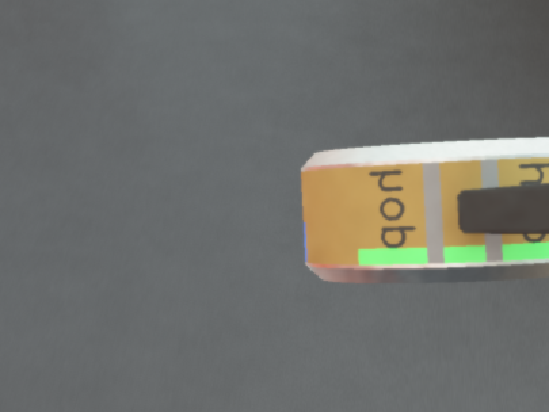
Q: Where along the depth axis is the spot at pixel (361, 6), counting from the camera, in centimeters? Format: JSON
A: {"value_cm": 216.4}
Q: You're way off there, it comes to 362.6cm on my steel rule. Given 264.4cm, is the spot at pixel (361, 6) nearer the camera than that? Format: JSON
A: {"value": false}
